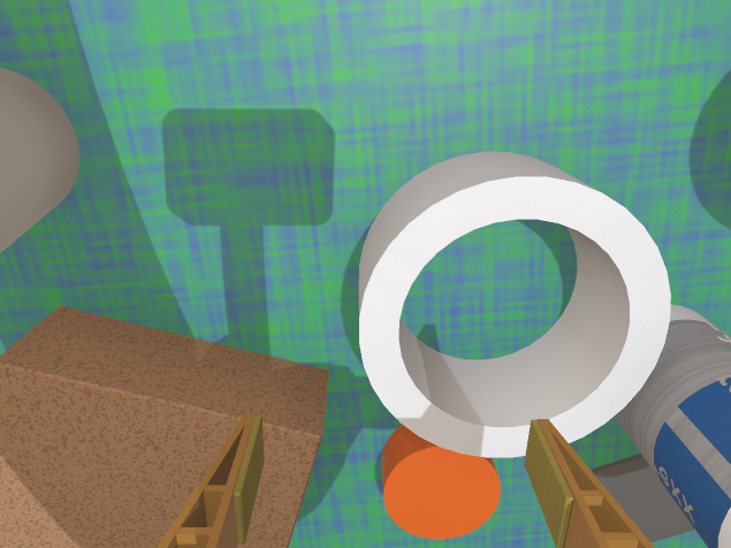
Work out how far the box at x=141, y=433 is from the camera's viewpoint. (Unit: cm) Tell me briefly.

20.1 centimeters.

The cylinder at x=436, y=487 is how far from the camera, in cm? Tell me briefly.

It's about 24.2 centimeters away.

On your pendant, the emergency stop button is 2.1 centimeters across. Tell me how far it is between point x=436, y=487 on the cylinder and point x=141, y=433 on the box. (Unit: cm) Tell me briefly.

Approximately 12.2 centimeters.

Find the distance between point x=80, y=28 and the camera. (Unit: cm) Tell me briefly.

It's roughly 19.8 centimeters from the lens.

